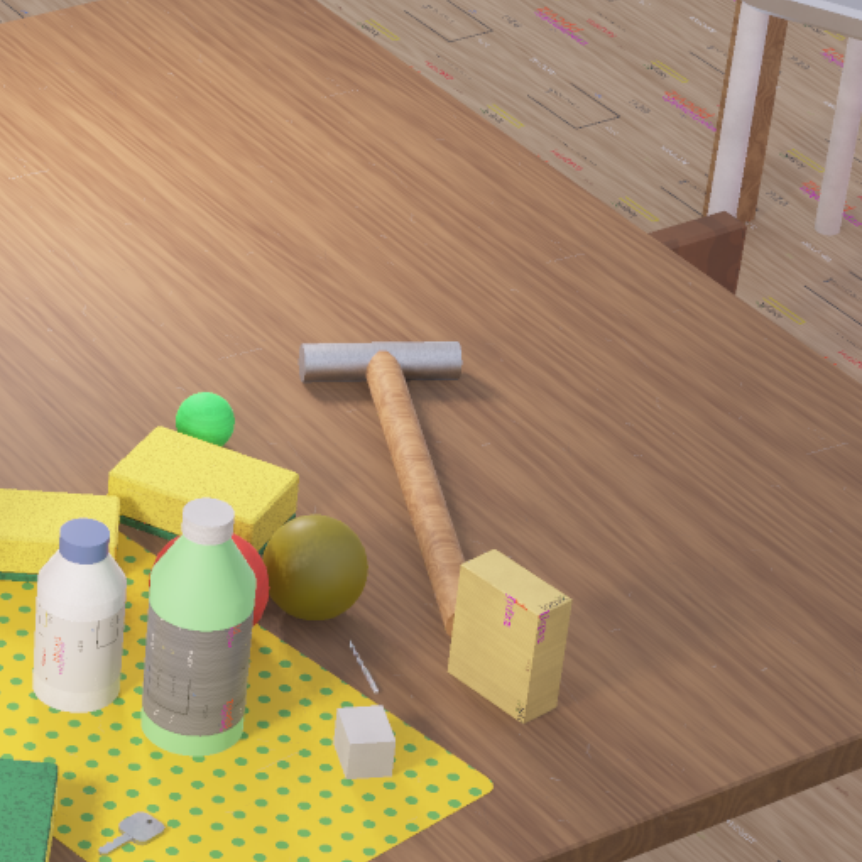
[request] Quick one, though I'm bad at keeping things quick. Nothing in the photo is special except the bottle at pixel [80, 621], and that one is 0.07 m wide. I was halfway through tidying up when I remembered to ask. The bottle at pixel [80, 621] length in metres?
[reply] 0.16 m
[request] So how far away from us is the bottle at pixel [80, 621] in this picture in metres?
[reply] 2.93 m
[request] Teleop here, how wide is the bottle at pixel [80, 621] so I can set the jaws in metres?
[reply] 0.07 m
